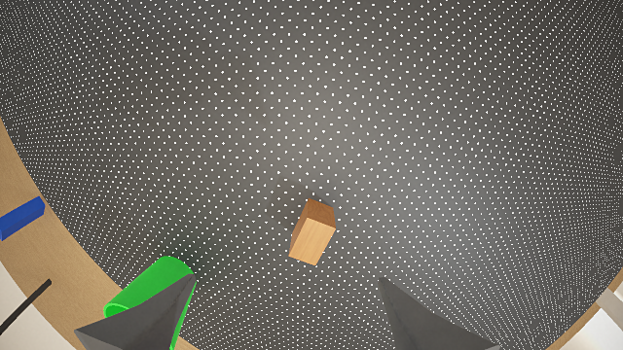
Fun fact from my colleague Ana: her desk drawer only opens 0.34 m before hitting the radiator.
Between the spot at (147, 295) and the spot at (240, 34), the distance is 0.26 m.
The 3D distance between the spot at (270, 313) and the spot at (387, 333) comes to 0.17 m.
